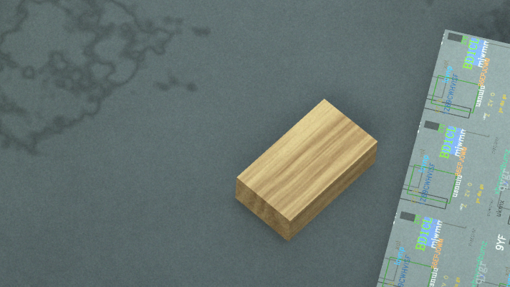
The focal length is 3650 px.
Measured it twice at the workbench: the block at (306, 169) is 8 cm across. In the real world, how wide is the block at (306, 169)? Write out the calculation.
Physical size = 8.0 cm (as stated)
There's nothing to calculate: the width is 8.0 cm.
